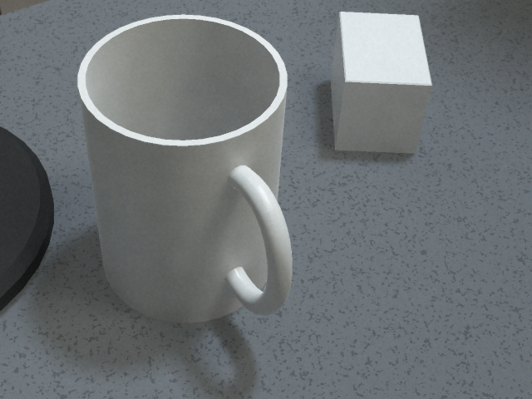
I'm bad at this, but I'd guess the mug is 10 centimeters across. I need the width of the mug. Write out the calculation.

Distance from the camera: about 35.5 cm
Endpoints: (89, 171), (280, 166)
Apparent size = sqrt((280 - 89)^2 + (171 - 166)^2) = 191 px
Focal length: about 850 px
True size = distance from the camera * apparent size / focal length = 35.5 * 191 / 850 = 8.0 cm
